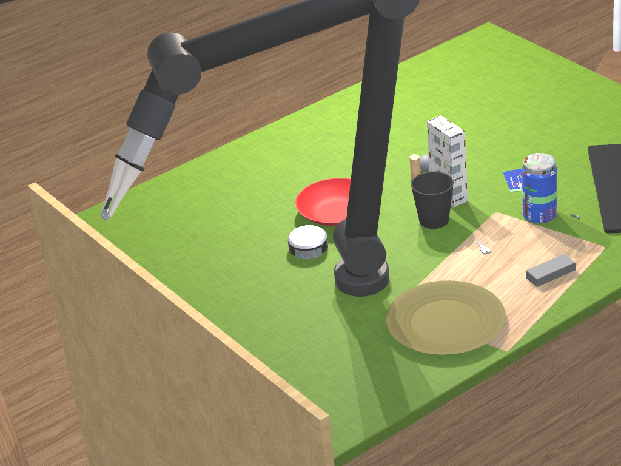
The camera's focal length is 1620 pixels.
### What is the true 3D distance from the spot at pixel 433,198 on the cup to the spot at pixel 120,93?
Approx. 8.5 ft.

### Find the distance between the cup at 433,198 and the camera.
Approx. 11.3 ft.

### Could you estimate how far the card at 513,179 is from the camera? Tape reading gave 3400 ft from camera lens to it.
3400 ft can't be right. It looks like about 12 ft.

